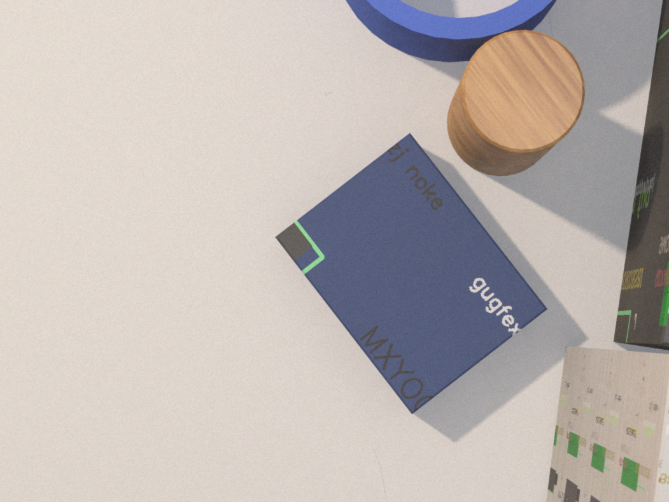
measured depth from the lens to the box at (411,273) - 23 inches
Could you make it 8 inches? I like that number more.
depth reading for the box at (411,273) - 23 inches
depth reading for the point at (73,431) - 24 inches
